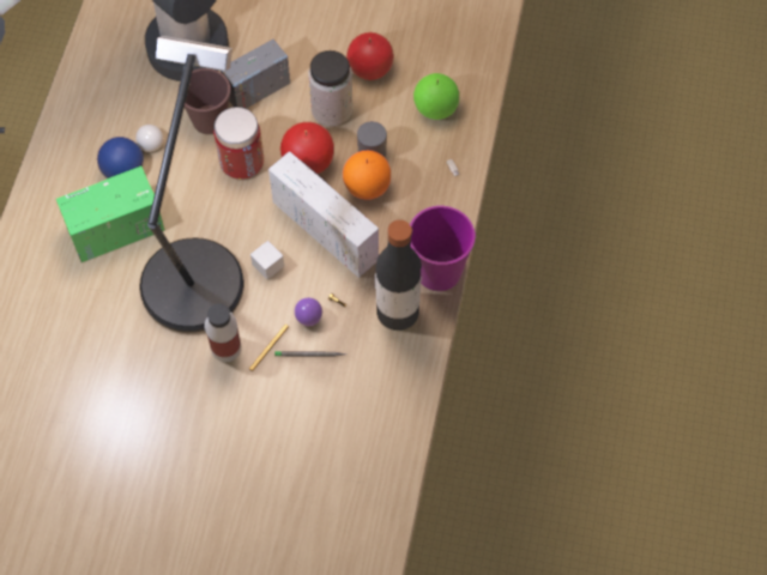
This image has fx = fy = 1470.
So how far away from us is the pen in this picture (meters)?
2.01m

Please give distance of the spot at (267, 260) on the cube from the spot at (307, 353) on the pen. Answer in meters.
0.15m

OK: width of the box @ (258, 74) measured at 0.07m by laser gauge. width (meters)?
0.07m

